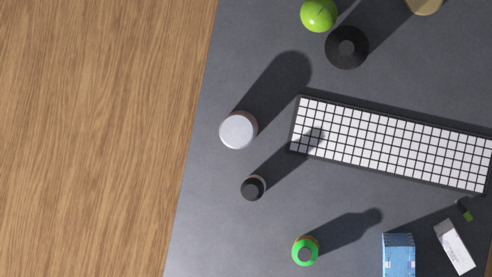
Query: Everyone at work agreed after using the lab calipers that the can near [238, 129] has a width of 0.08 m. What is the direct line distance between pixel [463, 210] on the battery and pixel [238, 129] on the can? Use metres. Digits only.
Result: 0.5
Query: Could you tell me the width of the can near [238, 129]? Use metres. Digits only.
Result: 0.08
